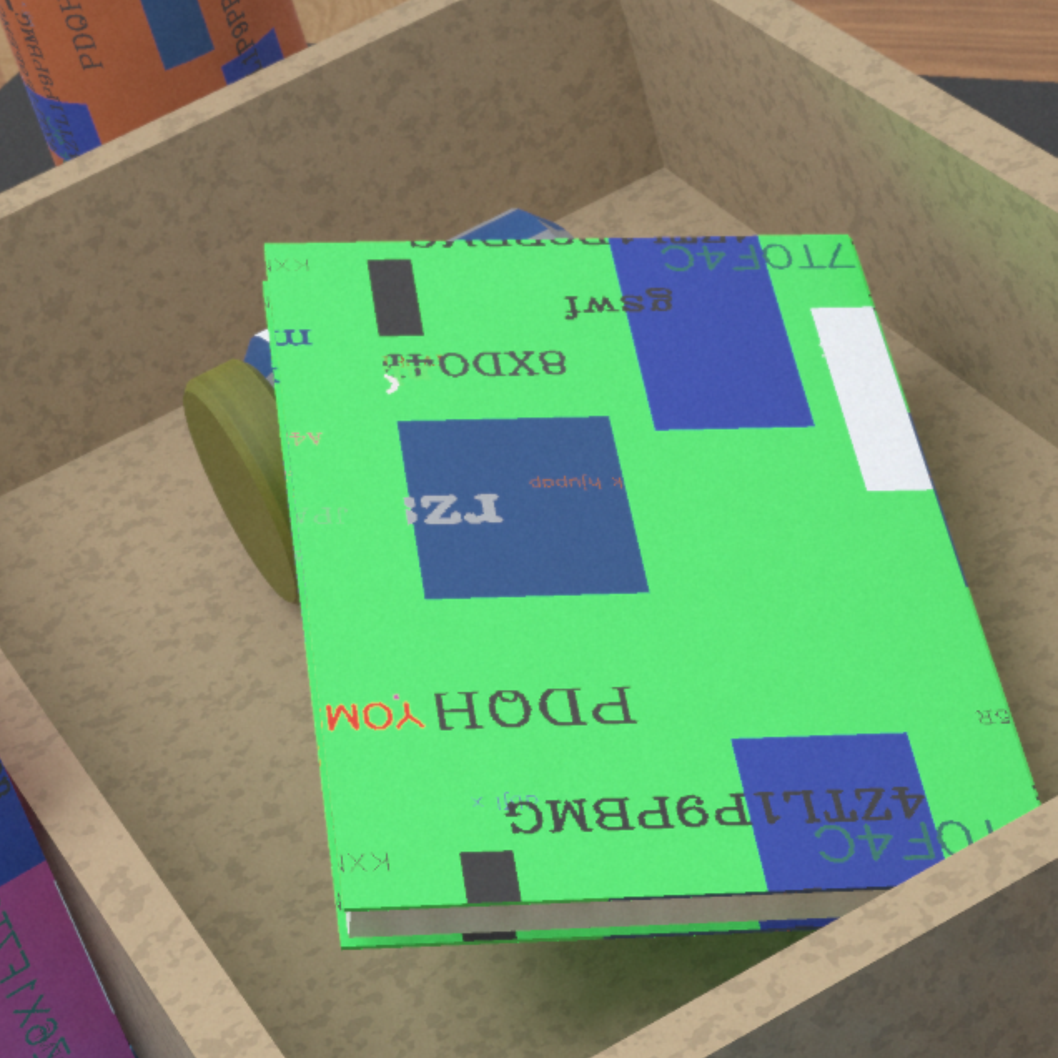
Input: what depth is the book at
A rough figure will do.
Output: 66 centimetres.
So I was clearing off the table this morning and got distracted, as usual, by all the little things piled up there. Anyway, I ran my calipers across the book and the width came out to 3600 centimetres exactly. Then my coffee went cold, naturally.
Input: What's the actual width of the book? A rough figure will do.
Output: Roughly 14 centimetres. The 3600 centimetres figure must have the wrong number or unit.
